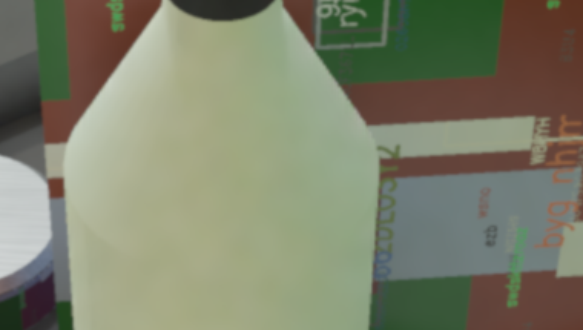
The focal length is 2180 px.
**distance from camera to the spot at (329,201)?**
Somewhere near 58.3 centimeters.

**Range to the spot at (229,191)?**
56.9 centimeters from the camera.

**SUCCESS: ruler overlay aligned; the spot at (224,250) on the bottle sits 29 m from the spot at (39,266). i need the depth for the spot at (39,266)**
About 85.5 centimeters from the camera.

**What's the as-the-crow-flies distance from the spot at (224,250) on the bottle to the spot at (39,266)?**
29 m can't be right. It looks like about 29.3 centimeters.

